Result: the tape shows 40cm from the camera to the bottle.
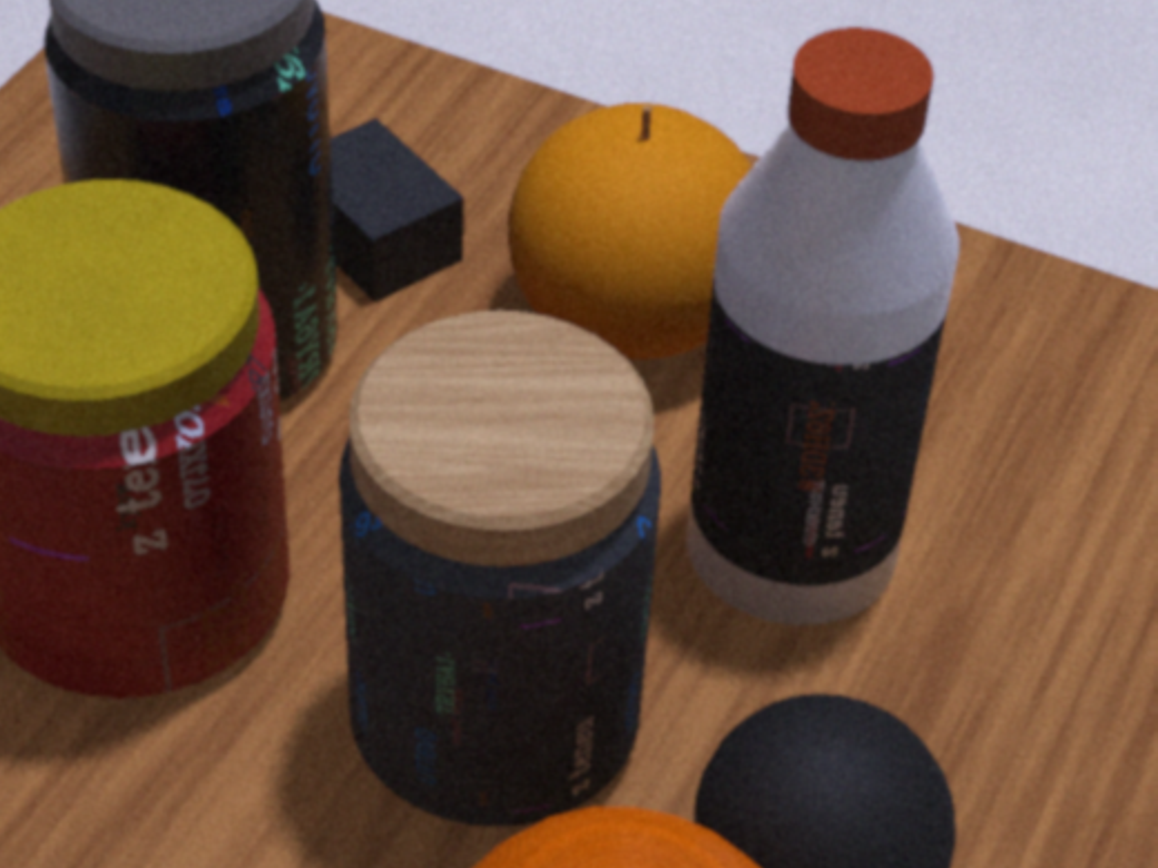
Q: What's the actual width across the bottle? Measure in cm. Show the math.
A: Distance from the camera: about 40.0 cm (from the question)
Opposite edges: (711, 312), (941, 338)
Span in pixels = sqrt((941 - 711)^2 + (338 - 312)^2) = 231 px
Focal length: about 2440 px
Physical span = distance from the camera * span in pixels / focal length = 40.0 * 231 / 2440 = 3.8 cm
